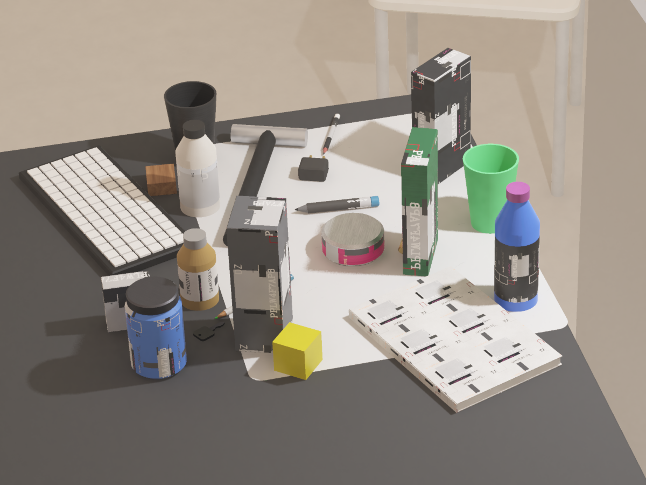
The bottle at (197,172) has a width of 0.05 m.
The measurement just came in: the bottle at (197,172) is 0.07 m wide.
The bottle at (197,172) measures 0.07 m across.
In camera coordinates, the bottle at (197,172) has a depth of 3.8 m.
